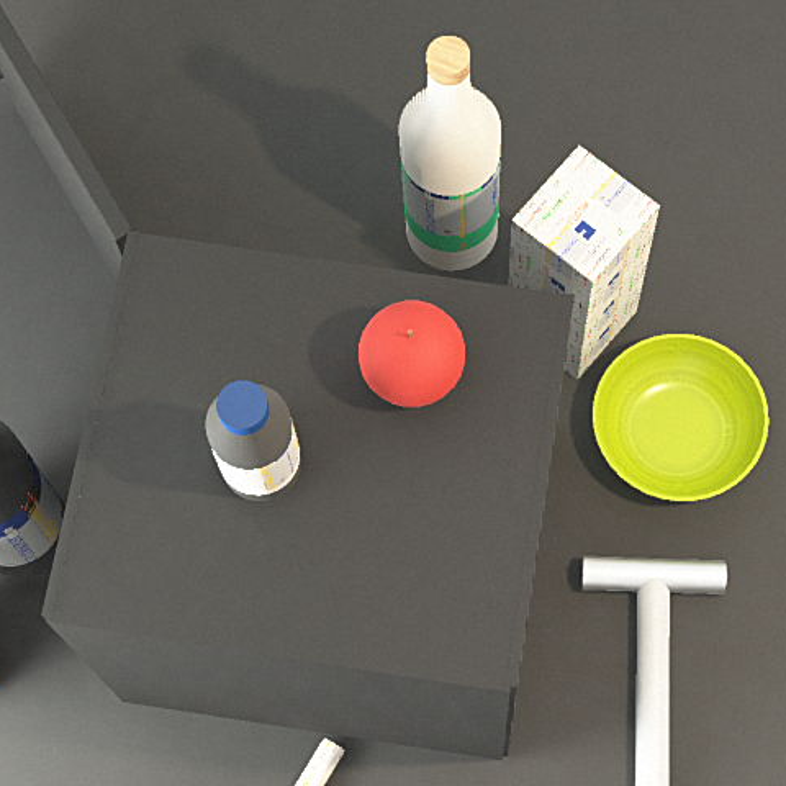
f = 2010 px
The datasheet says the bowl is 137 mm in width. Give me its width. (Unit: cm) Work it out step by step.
True size = 13.7 cm (as stated)
No estimate is needed, so the answer is 13.7 cm.
